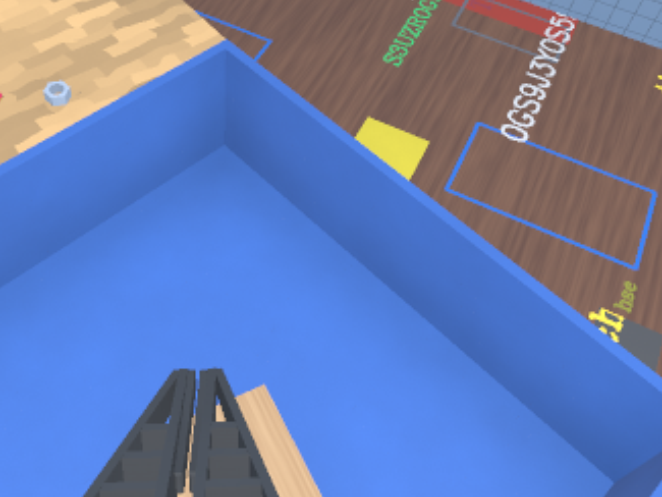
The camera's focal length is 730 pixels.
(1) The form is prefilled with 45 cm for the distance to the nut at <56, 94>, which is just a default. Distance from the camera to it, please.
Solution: 39.3 cm
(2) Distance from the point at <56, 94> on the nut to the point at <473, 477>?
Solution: 29 cm
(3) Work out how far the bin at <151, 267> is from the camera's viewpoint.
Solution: 34.3 cm
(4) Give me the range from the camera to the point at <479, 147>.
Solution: 41.9 cm
